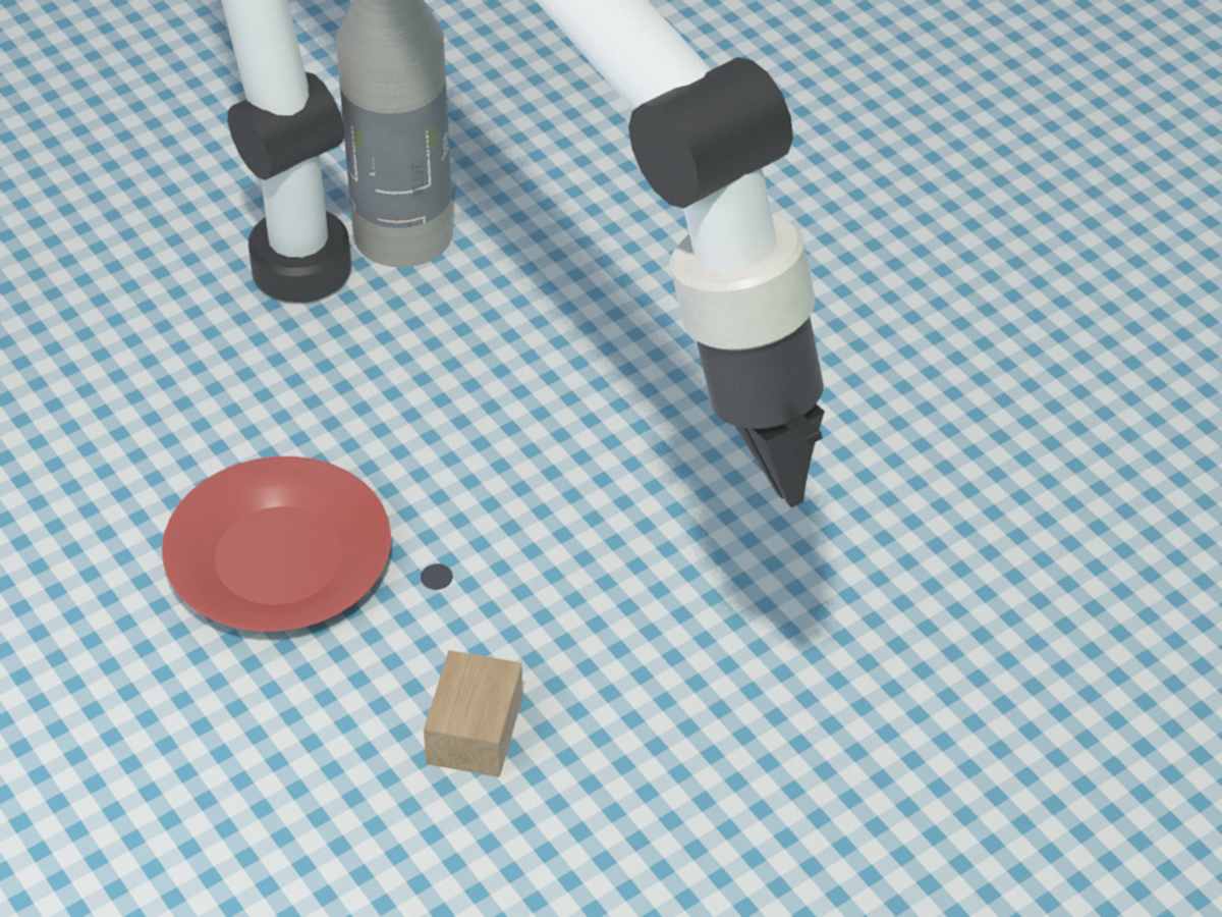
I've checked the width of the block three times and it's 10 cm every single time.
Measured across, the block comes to 10 cm.
